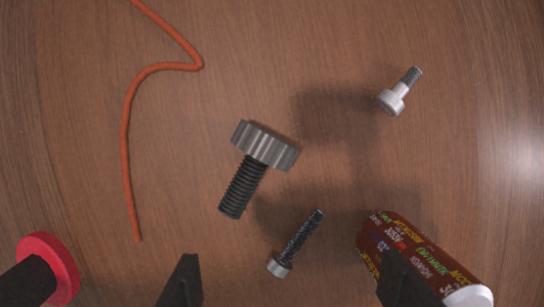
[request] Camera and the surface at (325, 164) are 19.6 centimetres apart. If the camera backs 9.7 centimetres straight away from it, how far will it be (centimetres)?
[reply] That would be 29.3 centimetres.
